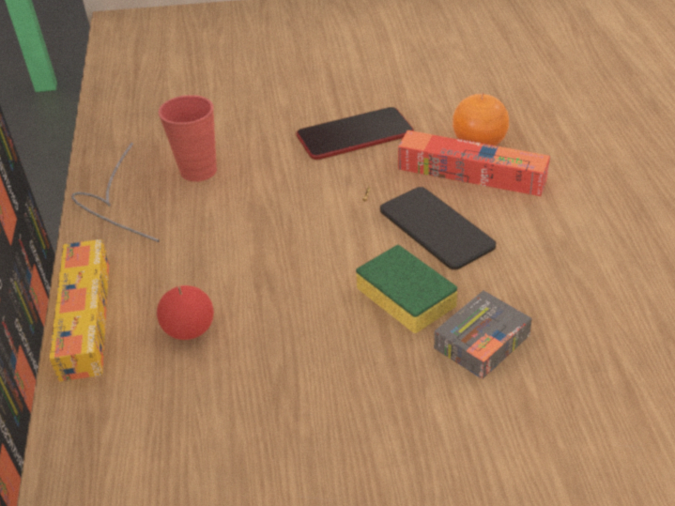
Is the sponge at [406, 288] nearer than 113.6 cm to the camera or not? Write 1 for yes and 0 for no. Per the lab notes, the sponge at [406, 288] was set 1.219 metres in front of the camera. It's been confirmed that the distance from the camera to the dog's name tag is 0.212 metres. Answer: 0
